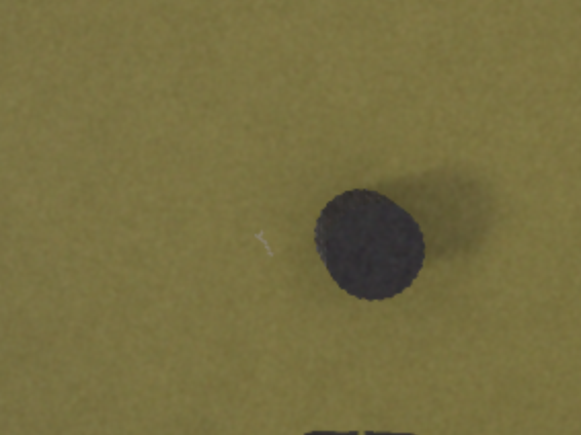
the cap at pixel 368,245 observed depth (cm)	18.2
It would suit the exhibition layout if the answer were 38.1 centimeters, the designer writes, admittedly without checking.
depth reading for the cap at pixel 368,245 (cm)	18.2
